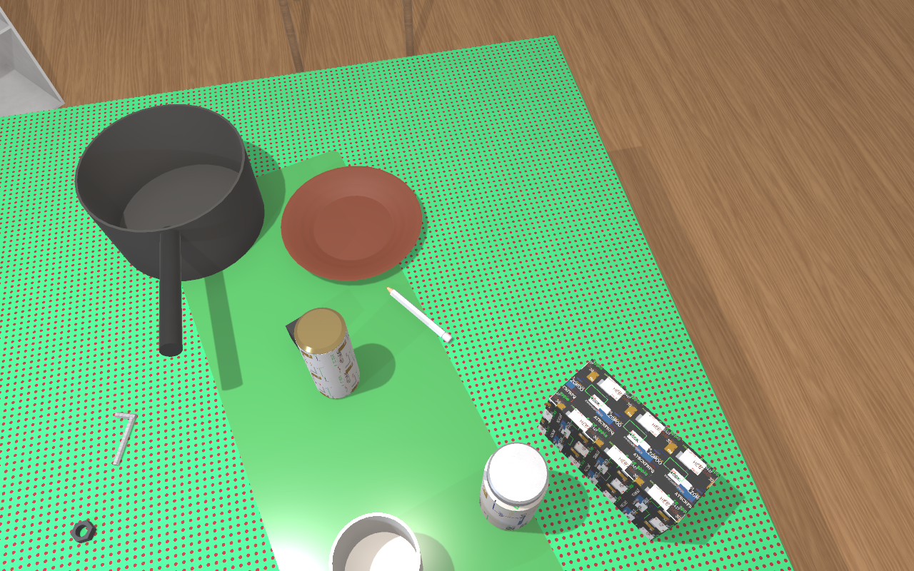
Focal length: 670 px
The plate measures 7.3 in across.
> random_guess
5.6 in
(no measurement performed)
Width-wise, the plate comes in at 7.3 in.
